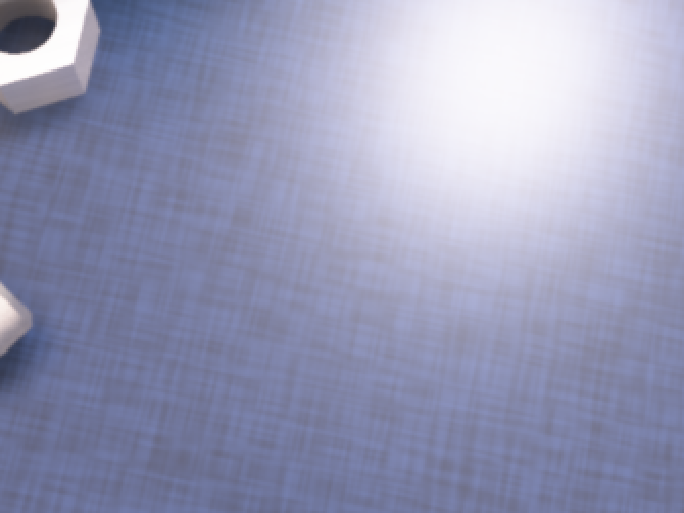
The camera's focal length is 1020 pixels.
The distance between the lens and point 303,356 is 257 mm.
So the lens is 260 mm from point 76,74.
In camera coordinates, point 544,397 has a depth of 255 mm.
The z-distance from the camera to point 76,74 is 260 mm.
